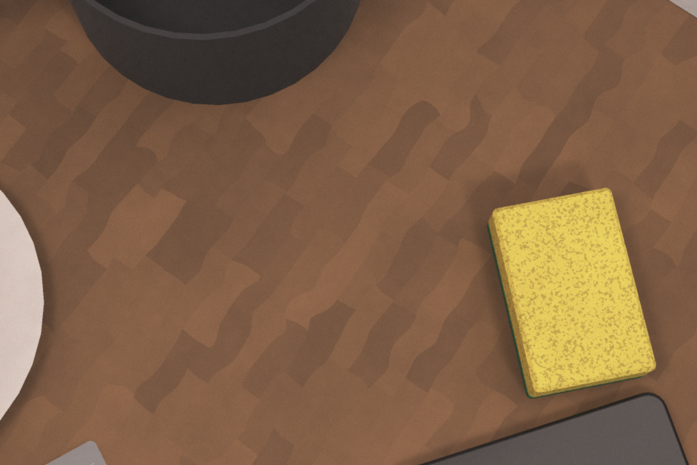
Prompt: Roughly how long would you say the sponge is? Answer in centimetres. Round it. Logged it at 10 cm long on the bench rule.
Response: 10 cm

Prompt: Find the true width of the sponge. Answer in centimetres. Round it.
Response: approx. 7 cm

